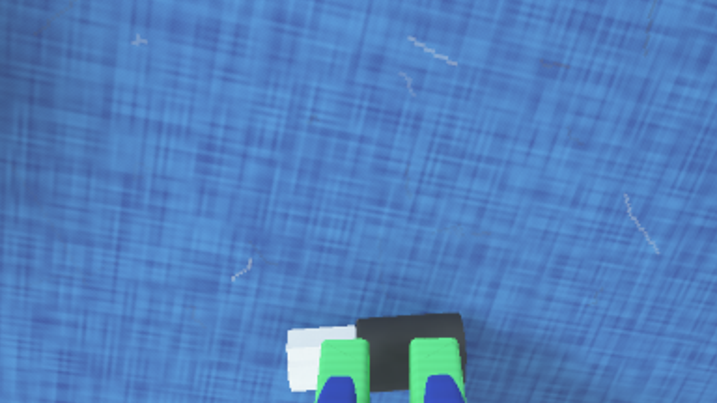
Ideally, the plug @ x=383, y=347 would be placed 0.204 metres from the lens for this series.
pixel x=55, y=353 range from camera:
0.172 metres
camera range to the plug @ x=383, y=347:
0.161 metres
